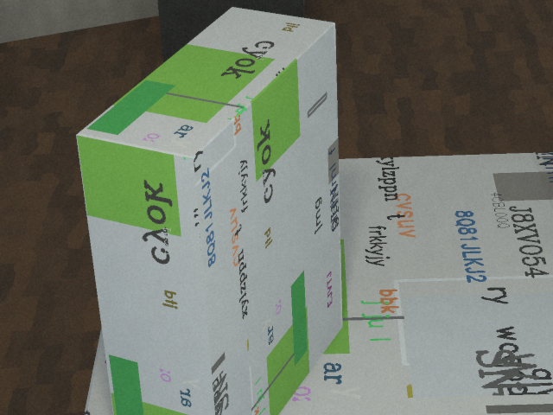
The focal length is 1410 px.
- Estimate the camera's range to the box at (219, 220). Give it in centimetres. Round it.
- About 69cm.
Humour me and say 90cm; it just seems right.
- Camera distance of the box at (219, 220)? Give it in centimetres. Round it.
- About 69cm.
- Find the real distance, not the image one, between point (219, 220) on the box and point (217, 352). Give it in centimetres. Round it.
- About 7cm.
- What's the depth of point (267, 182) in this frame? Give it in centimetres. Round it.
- About 73cm.
